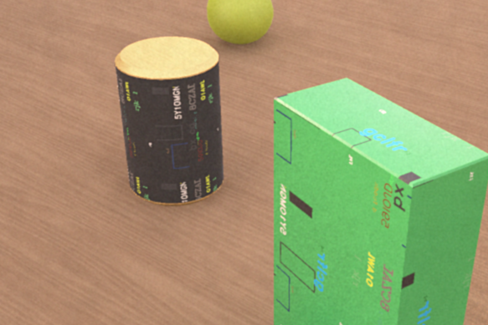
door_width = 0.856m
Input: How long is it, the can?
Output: Around 0.126m
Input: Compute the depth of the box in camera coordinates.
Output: Around 0.304m
